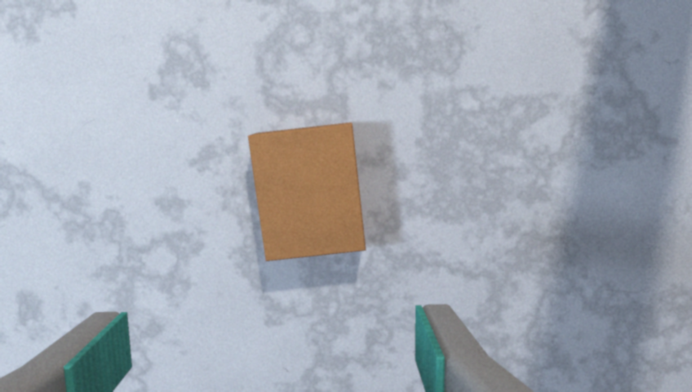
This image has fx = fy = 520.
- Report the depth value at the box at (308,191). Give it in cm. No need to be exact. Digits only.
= 27
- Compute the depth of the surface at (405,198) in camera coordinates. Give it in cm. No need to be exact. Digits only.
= 30
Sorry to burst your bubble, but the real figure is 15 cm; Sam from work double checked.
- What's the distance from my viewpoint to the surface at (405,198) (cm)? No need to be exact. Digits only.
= 15
